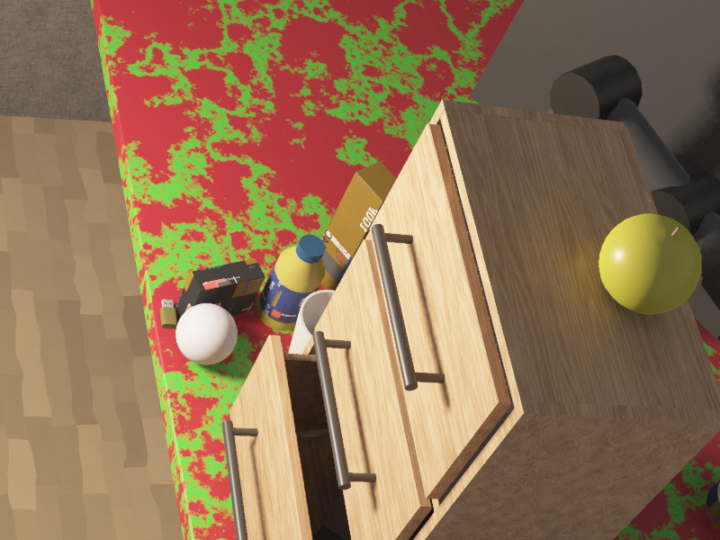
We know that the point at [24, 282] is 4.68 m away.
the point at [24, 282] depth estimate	4.68 m
